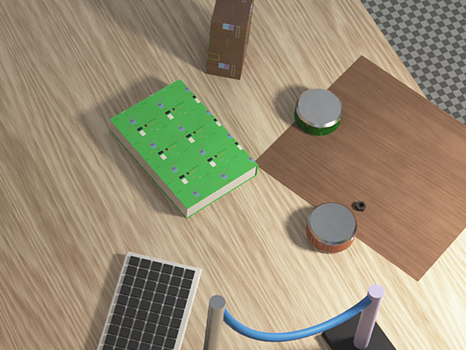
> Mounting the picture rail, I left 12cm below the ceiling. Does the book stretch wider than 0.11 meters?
yes
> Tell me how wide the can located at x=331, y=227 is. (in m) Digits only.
0.08
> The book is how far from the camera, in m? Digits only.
2.84
